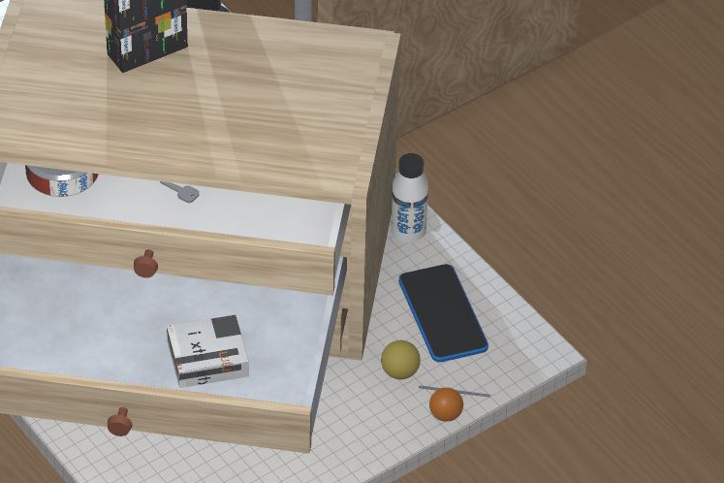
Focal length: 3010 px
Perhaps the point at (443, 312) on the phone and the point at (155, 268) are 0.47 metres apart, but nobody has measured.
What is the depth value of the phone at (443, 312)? Its depth is about 3.6 metres.
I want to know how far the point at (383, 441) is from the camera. It's 3.47 metres away.
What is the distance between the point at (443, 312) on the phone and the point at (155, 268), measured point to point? 0.42 metres or so.
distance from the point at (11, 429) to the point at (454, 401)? Around 1.31 metres, point to point.
